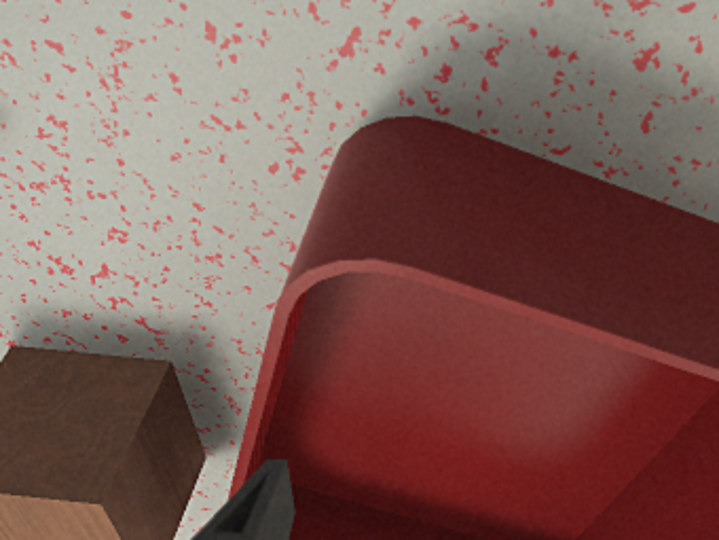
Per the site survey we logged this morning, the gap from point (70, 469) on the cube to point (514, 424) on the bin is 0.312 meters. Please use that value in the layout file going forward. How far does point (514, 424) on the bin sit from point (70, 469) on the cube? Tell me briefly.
The distance from point (70, 469) on the cube to point (514, 424) on the bin is 0.312 meters.
